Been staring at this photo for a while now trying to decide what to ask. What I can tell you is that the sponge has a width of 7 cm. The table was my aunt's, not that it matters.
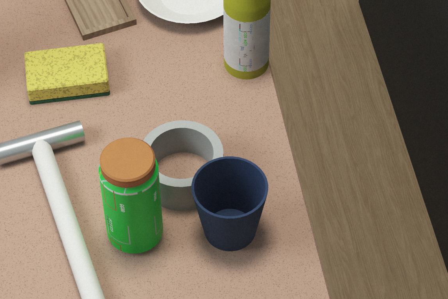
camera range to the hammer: 152 cm
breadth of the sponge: 7 cm
